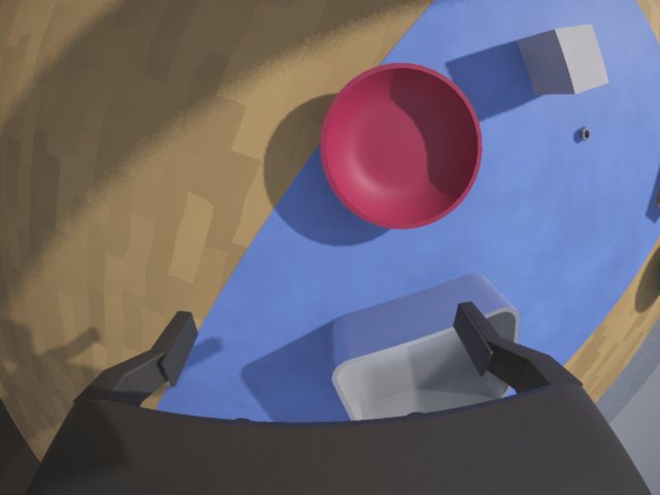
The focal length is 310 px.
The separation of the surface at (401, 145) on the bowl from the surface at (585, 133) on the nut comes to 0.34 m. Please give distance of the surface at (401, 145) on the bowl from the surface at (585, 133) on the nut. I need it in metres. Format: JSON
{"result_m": 0.34}
